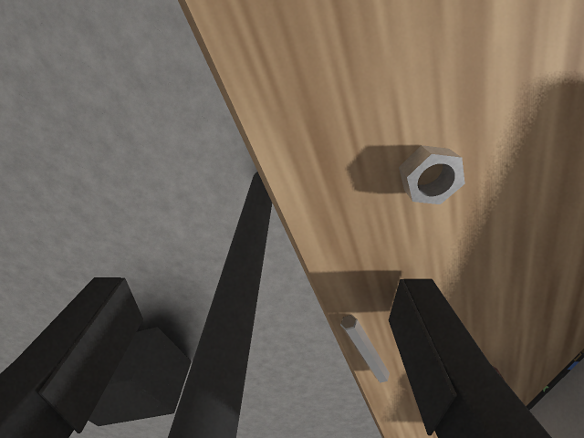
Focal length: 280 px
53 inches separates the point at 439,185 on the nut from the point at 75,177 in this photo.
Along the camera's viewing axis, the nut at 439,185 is 2.9 inches out.
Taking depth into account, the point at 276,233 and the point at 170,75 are 27.2 inches apart.
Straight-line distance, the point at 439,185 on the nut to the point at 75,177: 53 inches.
